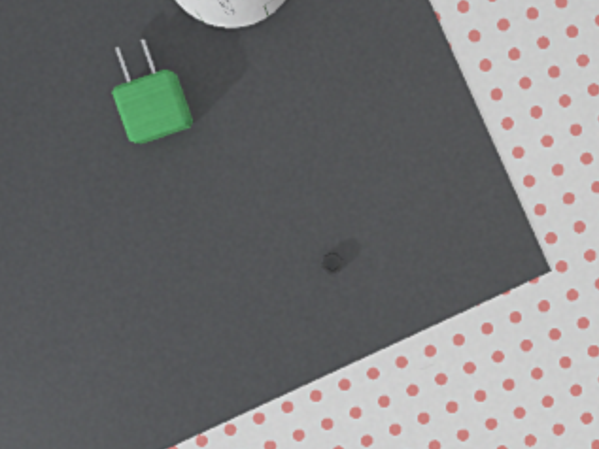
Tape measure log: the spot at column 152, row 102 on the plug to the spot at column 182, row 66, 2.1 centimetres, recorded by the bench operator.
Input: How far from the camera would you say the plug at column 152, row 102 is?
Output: Approx. 28 centimetres
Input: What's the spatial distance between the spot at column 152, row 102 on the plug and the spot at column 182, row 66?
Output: 2.1 centimetres
